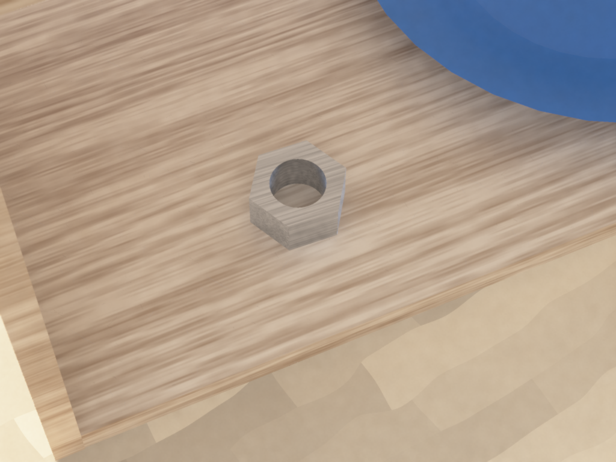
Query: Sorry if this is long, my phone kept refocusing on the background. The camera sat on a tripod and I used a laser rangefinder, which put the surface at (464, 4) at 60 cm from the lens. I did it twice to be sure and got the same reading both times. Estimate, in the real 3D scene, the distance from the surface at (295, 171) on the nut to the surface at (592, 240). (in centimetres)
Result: Roughly 11.3 cm
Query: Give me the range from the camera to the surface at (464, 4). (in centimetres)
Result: 60 cm
